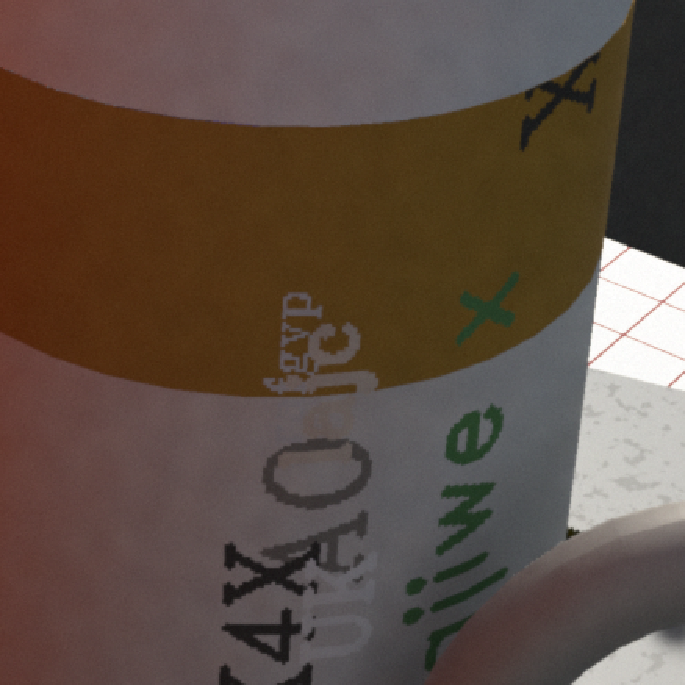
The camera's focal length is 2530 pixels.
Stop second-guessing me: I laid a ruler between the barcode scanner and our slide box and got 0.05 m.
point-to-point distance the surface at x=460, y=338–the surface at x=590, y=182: 0.018 m.
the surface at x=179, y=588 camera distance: 0.218 m.
